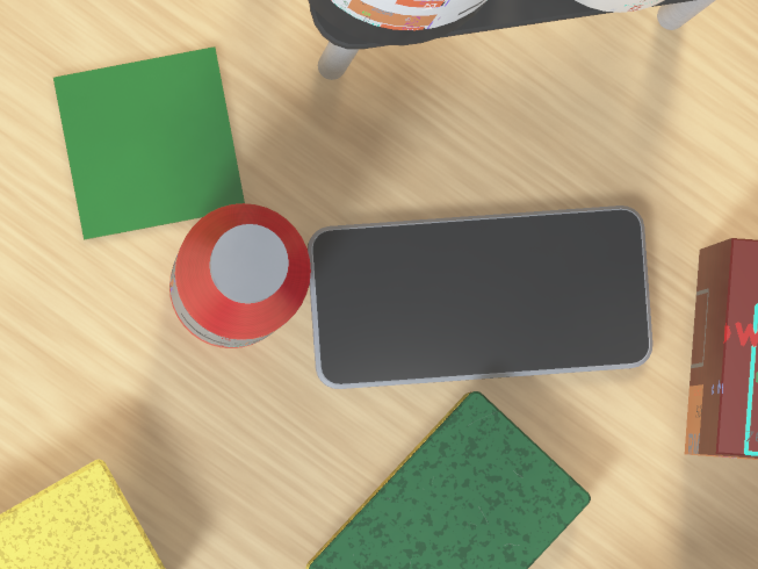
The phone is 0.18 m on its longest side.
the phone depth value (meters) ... 1.54
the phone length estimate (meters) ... 0.18
